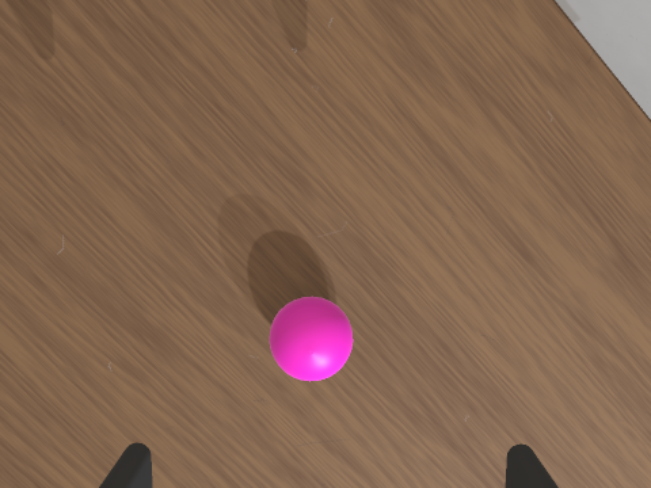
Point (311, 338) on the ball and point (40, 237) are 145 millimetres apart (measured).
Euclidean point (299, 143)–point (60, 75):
117 millimetres.
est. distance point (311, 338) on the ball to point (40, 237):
145 millimetres.
